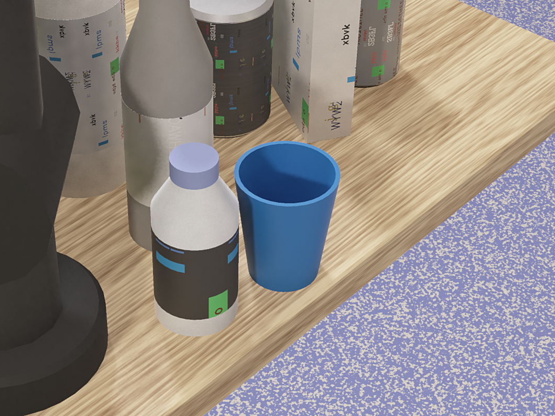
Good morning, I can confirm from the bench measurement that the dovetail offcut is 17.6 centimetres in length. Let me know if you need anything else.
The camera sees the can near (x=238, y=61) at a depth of 96.8 centimetres.
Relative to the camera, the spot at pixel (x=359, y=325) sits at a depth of 217.4 centimetres.
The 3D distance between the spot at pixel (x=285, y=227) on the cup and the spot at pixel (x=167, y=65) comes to 12.7 centimetres.
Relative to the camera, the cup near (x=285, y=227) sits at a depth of 83.7 centimetres.
